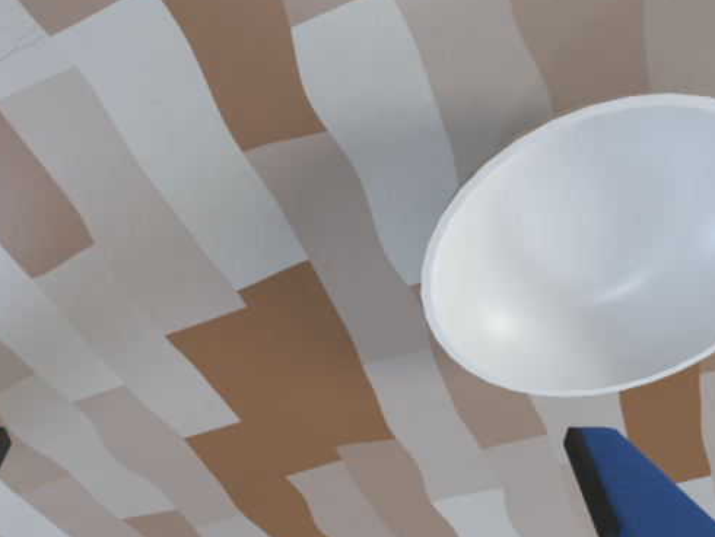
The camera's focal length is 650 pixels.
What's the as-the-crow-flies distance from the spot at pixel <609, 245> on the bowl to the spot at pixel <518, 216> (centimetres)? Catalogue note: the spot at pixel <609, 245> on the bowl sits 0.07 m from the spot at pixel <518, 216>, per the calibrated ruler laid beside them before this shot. 7 cm
